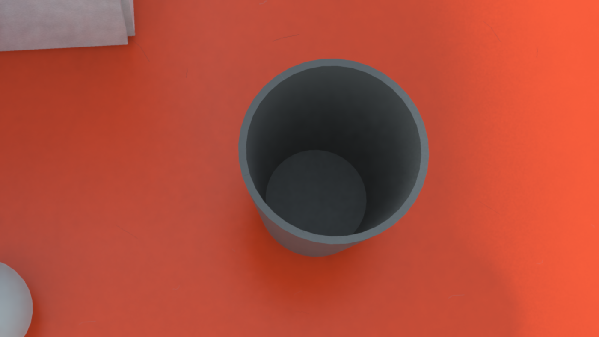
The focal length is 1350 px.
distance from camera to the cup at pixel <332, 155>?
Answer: 61.4 centimeters
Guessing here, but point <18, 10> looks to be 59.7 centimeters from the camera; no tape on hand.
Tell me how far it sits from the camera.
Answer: 56.8 centimeters
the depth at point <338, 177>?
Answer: 61.2 centimeters
